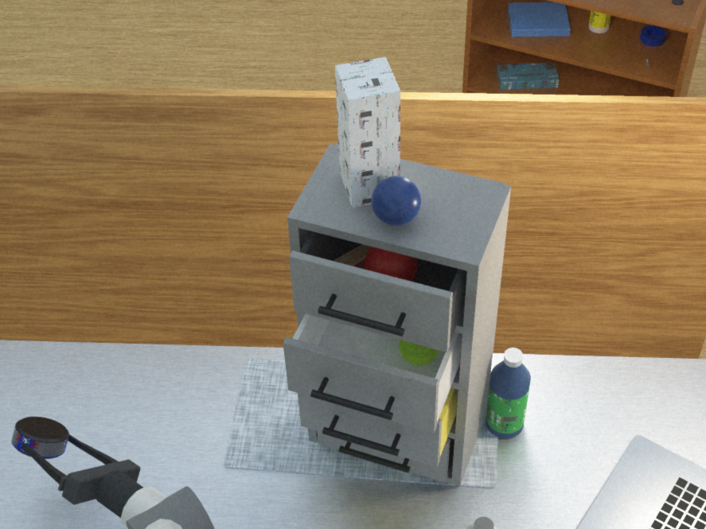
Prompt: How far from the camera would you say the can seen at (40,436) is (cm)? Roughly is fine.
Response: Somewhere near 175 centimeters.

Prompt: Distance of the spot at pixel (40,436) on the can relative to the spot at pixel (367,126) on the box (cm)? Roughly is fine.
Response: Approximately 75 centimeters.

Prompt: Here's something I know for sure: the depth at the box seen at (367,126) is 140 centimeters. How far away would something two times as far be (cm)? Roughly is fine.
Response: It works out to 280 centimeters.

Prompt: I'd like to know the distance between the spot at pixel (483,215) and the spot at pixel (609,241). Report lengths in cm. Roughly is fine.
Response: I get 82 centimeters.

